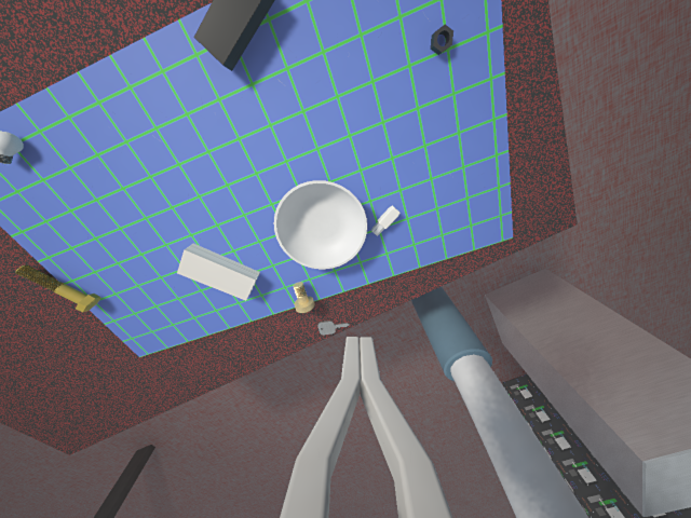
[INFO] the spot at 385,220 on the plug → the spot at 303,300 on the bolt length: 170 mm
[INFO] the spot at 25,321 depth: 398 mm
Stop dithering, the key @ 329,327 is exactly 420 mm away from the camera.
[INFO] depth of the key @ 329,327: 420 mm
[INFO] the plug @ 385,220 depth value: 325 mm
